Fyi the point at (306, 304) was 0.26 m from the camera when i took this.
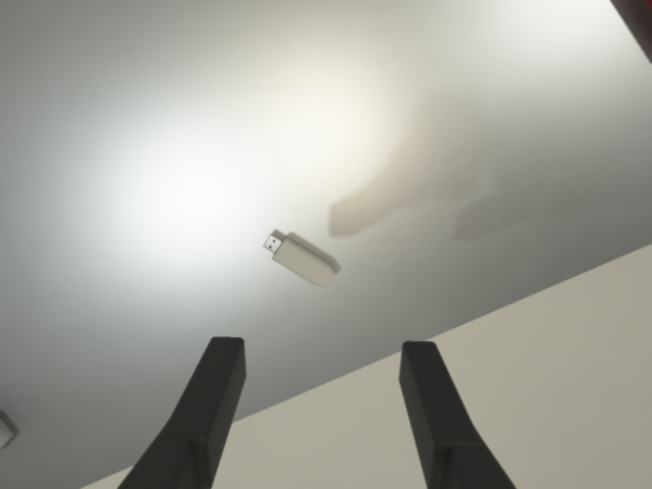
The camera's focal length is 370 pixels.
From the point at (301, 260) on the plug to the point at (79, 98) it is 0.16 m.
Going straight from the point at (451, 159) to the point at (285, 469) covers 0.28 m.
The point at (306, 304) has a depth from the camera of 0.26 m.
